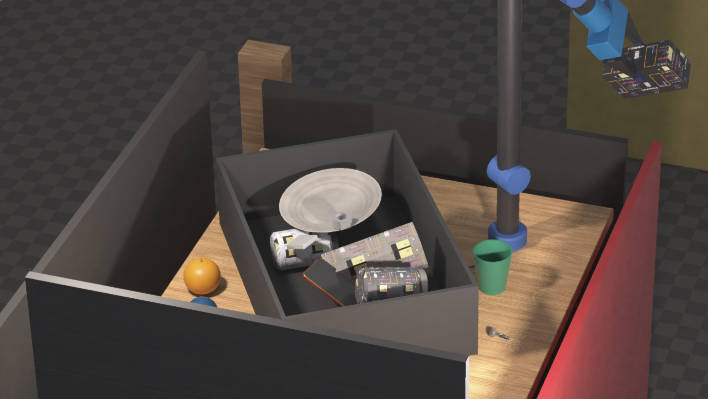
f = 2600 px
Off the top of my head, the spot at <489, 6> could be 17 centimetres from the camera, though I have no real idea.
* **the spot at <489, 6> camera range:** 792 centimetres.
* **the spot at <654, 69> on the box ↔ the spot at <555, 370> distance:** 88 centimetres.
